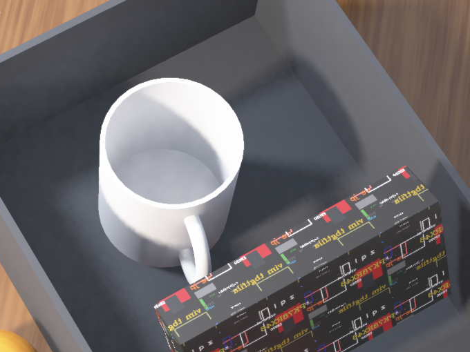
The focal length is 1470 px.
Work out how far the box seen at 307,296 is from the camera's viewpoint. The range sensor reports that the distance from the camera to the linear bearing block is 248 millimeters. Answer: 872 millimeters
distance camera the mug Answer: 1033 millimeters
